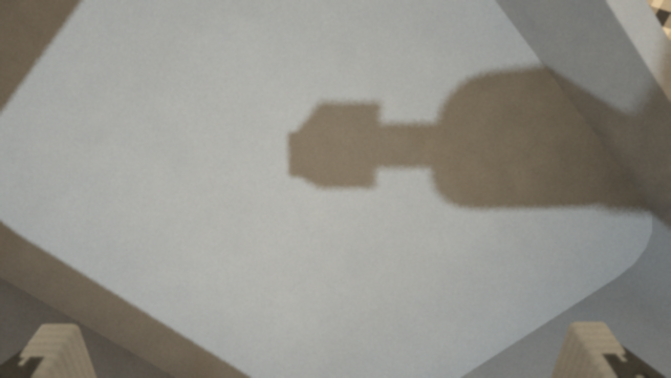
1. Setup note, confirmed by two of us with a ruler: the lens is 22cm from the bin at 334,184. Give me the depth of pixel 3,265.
23.4cm
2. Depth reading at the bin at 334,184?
22cm
